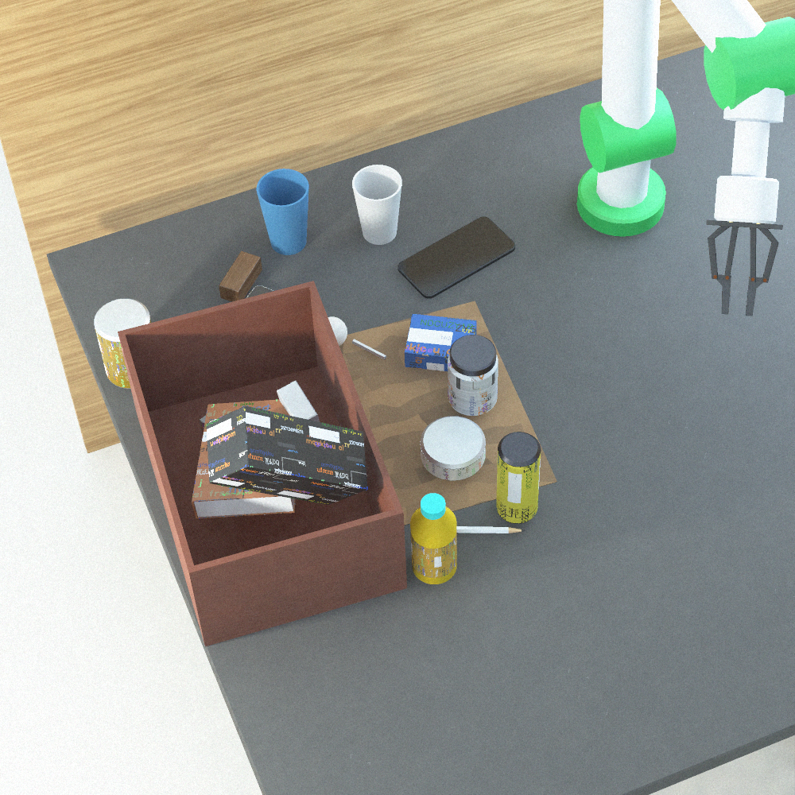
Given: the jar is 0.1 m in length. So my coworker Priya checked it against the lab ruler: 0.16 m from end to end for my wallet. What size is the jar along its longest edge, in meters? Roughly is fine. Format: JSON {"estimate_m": 0.1}
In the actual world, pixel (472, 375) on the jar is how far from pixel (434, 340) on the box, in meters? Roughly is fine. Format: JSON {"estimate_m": 0.1}
